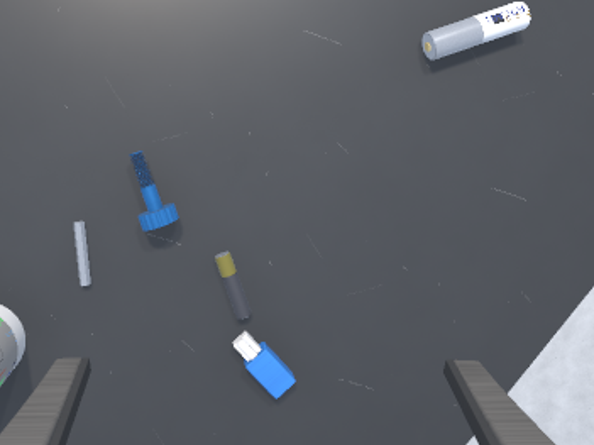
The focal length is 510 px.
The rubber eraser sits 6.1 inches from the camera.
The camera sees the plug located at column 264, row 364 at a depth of 13.6 inches.
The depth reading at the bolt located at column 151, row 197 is 12.2 inches.
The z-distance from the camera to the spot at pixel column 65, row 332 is 13 inches.
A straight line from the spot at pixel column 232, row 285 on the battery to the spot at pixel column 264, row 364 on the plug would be 2.2 inches long.
